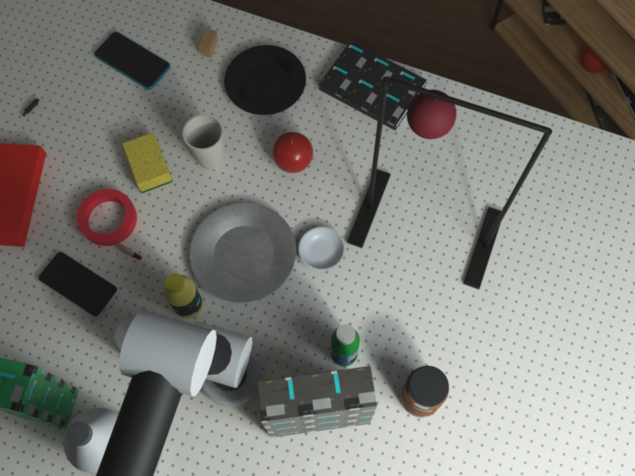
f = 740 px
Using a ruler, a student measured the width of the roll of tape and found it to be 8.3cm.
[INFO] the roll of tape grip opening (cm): 8.3
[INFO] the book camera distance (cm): 116.1
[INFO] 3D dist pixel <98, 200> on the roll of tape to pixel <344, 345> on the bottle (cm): 44
